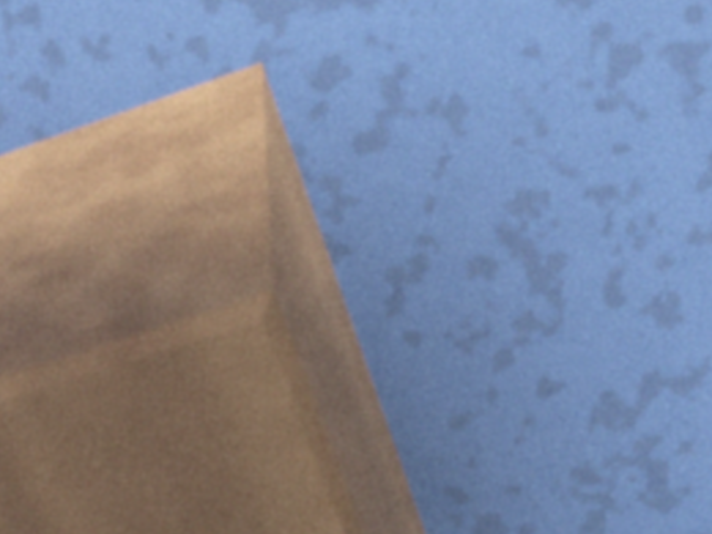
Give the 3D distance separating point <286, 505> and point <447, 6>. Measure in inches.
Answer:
1.8
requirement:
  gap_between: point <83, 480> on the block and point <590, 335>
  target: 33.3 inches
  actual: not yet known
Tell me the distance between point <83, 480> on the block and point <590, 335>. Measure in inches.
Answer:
2.2
